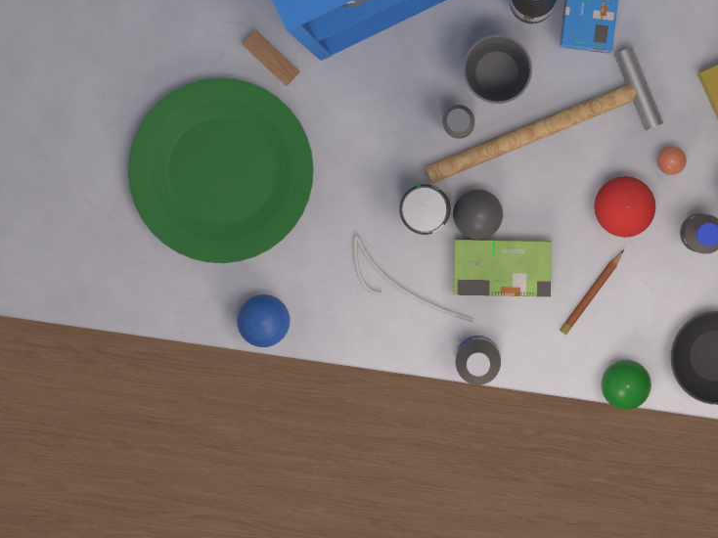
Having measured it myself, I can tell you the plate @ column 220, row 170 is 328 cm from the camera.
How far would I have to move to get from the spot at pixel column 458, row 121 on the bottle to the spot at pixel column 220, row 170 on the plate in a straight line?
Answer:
It comes to 35 cm.
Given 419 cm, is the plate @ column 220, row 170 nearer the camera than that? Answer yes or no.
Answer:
yes
